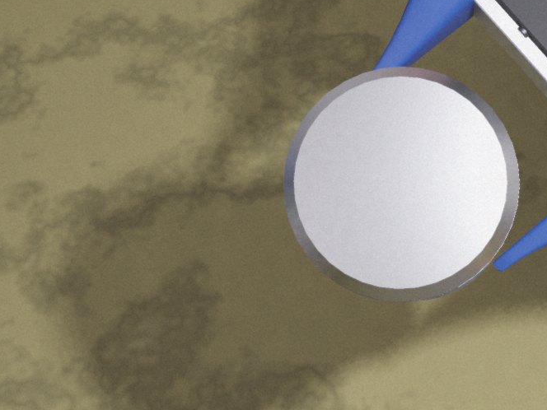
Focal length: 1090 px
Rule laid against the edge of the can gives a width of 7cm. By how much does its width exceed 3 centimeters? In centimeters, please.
4 centimeters
